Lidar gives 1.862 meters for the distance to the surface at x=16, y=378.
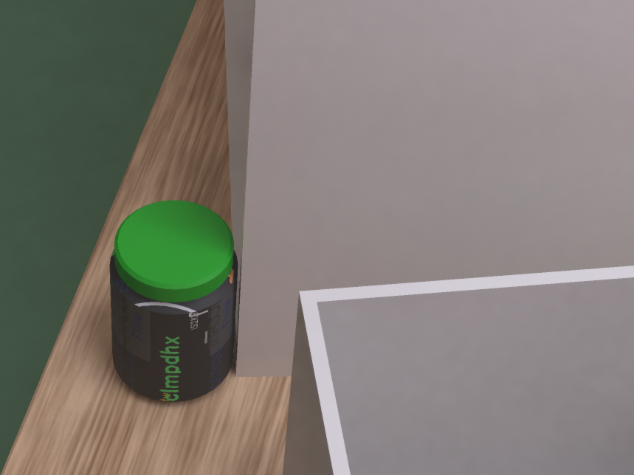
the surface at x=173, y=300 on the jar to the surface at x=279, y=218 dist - 0.075 meters
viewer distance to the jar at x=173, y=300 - 0.97 meters
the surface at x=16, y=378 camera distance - 1.862 meters
